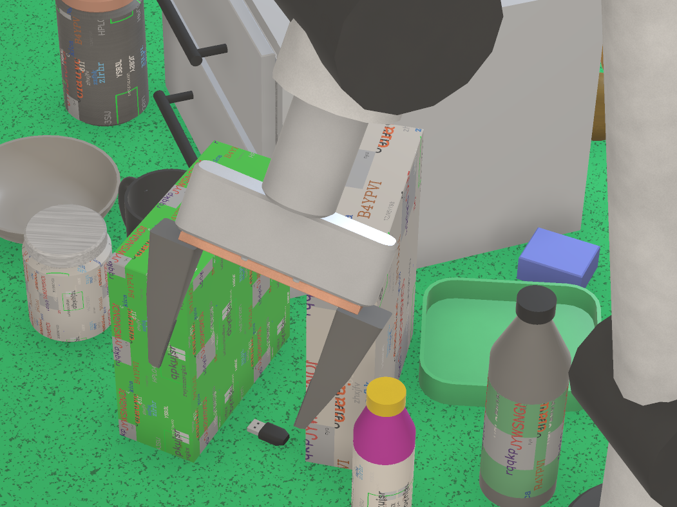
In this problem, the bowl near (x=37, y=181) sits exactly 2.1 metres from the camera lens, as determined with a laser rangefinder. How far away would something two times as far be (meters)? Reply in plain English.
That comes to 4.2 metres.
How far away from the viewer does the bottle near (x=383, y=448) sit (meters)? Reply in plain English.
The depth is 1.69 metres.
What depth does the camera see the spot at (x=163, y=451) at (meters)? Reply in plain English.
1.83 metres.
